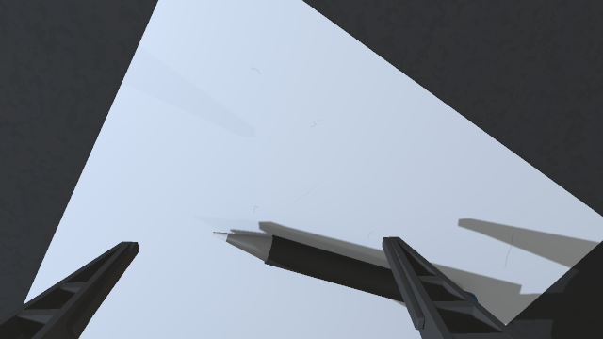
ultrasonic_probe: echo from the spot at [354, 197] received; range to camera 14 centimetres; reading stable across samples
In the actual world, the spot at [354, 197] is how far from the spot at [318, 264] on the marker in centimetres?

3.1 centimetres

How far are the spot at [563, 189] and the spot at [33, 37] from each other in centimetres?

20.6 centimetres

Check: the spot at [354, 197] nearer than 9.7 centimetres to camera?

no

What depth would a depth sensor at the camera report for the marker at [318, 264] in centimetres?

13.9 centimetres

